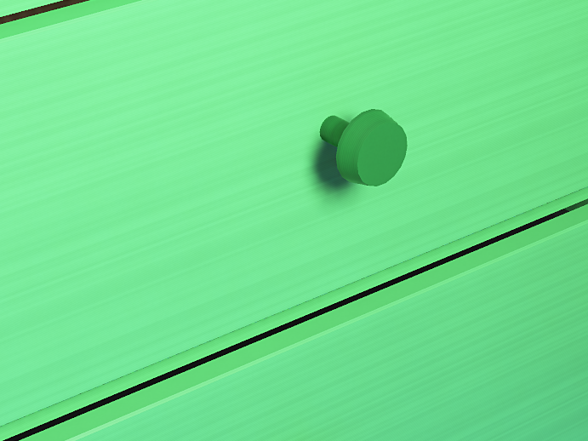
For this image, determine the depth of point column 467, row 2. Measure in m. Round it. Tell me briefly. Close to 0.77 metres.
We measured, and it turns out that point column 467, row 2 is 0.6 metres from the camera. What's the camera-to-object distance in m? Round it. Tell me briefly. It's 0.6 metres.
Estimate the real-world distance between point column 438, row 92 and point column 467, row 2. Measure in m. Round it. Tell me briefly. It comes to 0.03 metres.
